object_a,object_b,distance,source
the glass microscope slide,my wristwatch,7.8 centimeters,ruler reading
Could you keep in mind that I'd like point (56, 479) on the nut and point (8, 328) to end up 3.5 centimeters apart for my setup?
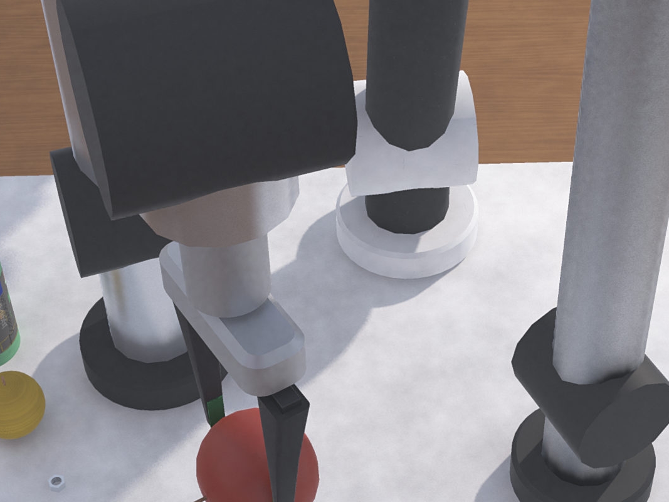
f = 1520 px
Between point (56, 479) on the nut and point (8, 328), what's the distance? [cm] 16 centimeters
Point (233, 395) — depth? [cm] 137.4 centimeters
